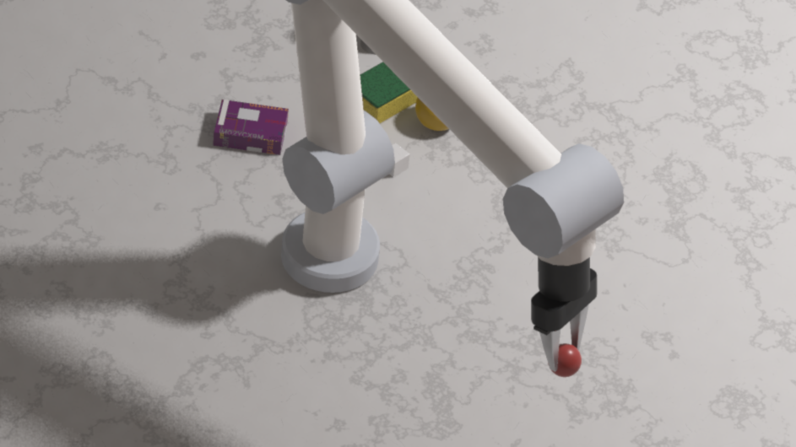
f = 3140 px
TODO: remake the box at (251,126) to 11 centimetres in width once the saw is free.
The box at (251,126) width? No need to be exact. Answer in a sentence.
My estimate is 10 centimetres.
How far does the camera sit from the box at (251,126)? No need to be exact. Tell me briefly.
About 439 centimetres from the camera.
